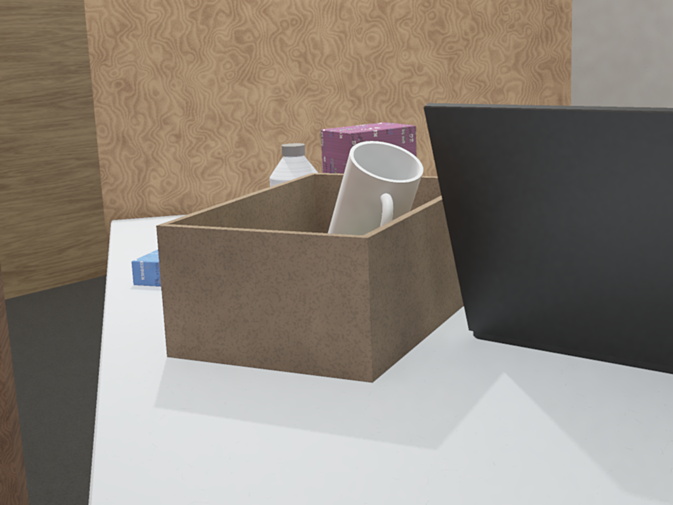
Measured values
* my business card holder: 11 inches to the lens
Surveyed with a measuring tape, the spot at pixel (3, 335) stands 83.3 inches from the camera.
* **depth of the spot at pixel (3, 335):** 83.3 inches
